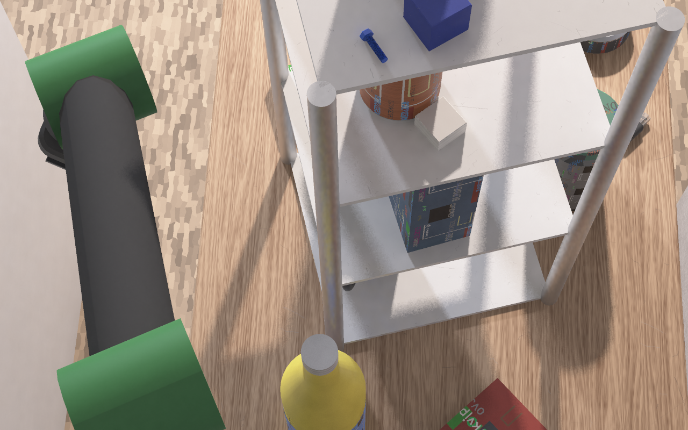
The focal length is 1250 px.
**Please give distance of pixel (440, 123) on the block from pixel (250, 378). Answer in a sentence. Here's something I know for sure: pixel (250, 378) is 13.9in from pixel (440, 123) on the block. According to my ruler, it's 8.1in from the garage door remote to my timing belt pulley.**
The vector from pixel (440, 123) on the block to pixel (250, 378) has a length of 13.9in.

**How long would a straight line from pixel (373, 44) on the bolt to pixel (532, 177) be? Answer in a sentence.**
The distance from pixel (373, 44) on the bolt to pixel (532, 177) is 13.1in.

